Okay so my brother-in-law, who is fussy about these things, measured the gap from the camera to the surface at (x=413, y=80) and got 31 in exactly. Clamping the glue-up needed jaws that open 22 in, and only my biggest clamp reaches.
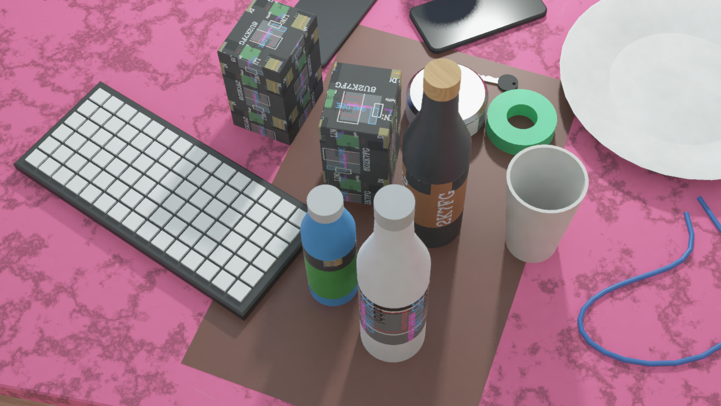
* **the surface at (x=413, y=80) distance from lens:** 31 in
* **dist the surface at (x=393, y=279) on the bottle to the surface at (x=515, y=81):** 12 in
